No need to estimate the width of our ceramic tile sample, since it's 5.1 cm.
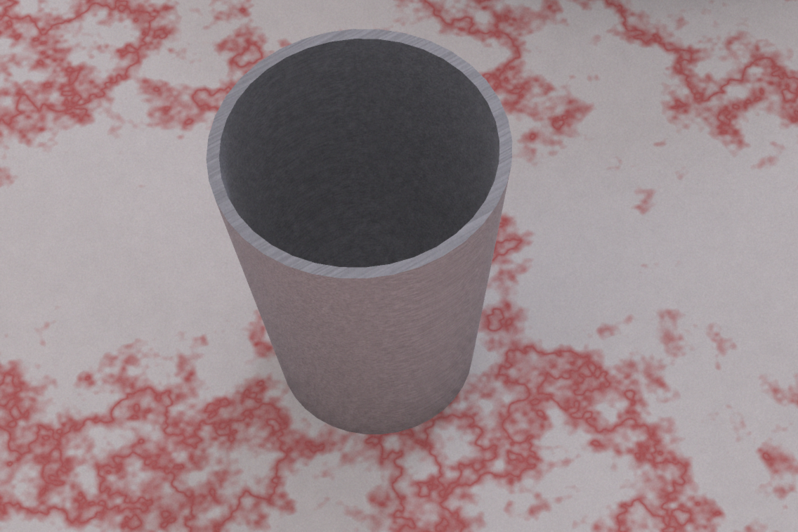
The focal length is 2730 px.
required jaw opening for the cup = 6.8 cm.
